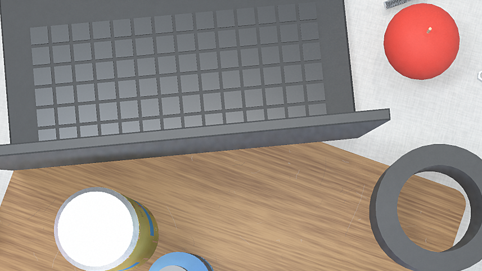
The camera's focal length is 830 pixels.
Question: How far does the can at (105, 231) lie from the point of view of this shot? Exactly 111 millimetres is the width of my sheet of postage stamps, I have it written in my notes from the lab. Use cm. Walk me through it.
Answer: Actual size ≈ 6.4 cm
Edge pixels: (86, 270), (124, 196)
Apparent size = √((124 - 86)² + (270 - 196)²) = 83 px
Distance from the camera = focal length × actual size / apparent size = 830 × 6.4 / 83 = 64.0 cm
